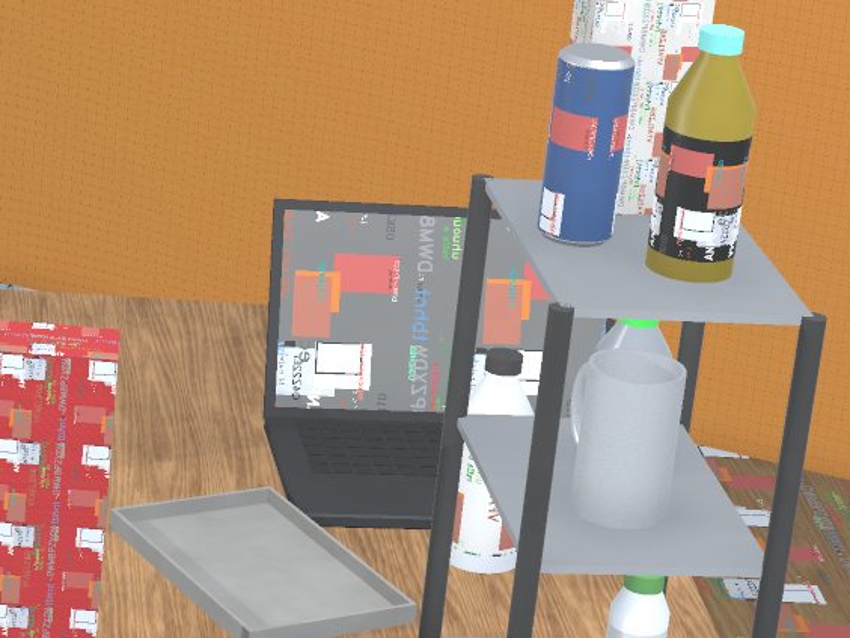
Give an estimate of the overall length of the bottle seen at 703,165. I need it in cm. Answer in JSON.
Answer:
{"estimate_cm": 18}
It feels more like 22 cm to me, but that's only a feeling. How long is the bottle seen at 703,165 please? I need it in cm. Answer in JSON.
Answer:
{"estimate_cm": 18}
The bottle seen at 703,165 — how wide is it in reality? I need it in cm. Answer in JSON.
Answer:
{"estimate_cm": 6}
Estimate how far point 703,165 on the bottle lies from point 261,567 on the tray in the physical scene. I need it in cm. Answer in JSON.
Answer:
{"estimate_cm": 61}
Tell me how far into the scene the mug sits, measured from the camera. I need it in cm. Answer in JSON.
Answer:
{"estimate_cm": 231}
